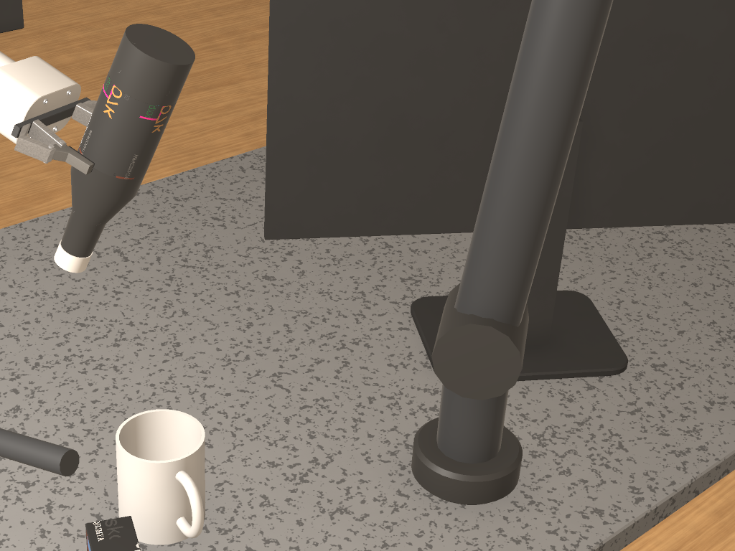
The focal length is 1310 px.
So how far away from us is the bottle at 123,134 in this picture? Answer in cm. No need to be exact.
107 cm

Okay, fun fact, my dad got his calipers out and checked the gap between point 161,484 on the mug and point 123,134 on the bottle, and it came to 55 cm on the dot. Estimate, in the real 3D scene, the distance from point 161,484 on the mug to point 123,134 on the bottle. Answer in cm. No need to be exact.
55 cm

